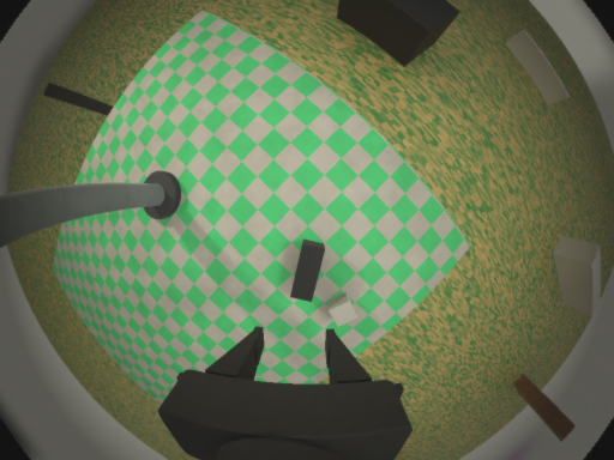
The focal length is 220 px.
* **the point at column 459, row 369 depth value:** 129.1 centimetres
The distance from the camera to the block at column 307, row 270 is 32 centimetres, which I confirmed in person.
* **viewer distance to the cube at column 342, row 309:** 33.7 centimetres
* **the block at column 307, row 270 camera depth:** 32 centimetres
